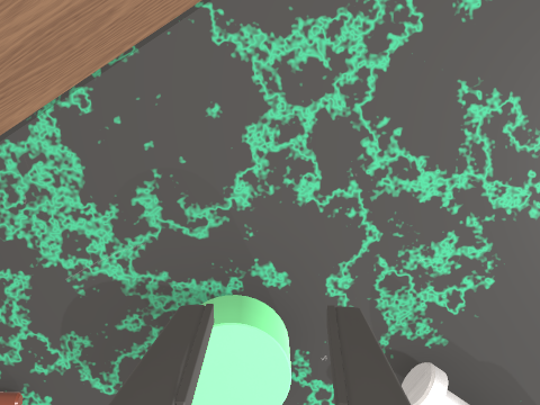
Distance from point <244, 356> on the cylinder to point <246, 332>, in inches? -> Approximately 0.4 inches.
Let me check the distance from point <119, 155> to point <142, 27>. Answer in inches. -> Roughly 26.2 inches in a straight line.
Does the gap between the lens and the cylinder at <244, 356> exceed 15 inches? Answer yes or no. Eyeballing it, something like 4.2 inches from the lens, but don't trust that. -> No.
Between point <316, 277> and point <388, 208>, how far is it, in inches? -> About 1.6 inches, straight-line.
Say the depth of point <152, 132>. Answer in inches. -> 9.8 inches, roughly.
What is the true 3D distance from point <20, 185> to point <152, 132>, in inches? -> Somewhere around 2.2 inches.
